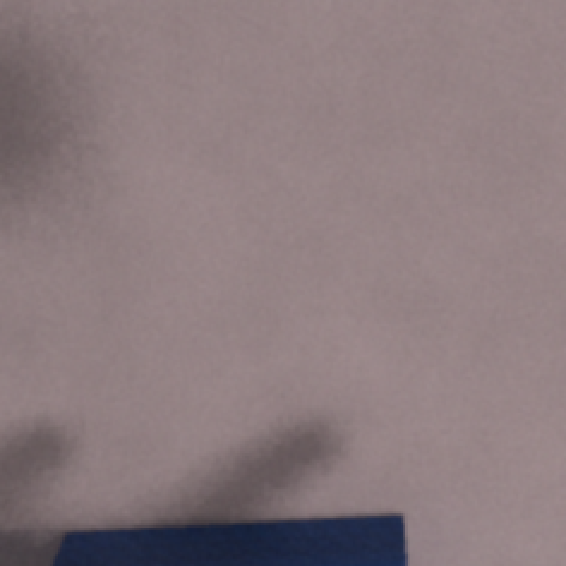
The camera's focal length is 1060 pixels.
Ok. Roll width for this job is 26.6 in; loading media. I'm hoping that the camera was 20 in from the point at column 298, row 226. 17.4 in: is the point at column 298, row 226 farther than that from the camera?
nope

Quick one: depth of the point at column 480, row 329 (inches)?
8.8

